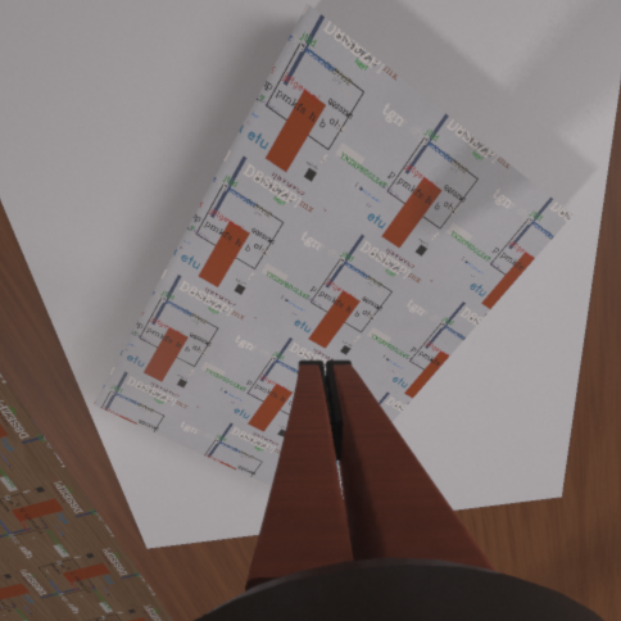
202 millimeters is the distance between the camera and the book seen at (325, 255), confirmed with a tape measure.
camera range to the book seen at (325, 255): 202 millimeters
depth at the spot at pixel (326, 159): 186 millimeters
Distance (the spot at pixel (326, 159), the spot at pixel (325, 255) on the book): 43 millimeters
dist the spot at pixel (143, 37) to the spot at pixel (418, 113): 123 millimeters
